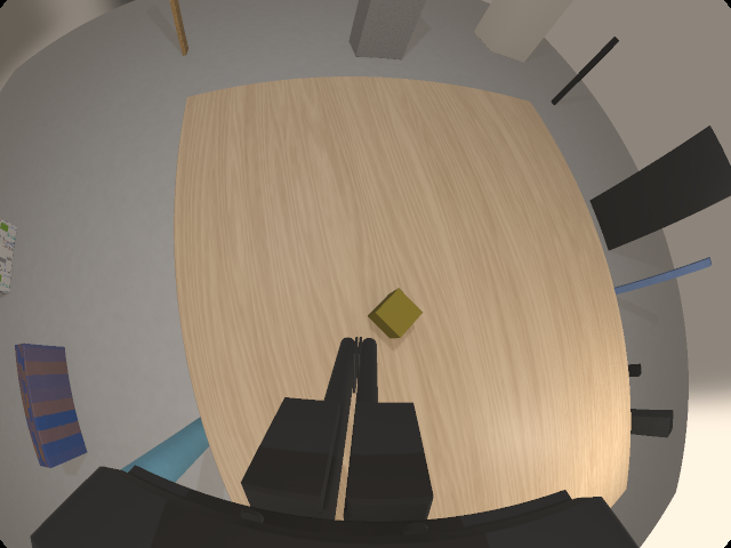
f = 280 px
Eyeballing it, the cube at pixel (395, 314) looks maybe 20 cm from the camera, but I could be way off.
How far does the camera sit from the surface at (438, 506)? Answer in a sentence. It's about 37 cm away.
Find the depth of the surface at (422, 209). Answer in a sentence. It's 50.2 cm away.
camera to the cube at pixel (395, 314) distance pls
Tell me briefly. About 39 cm.
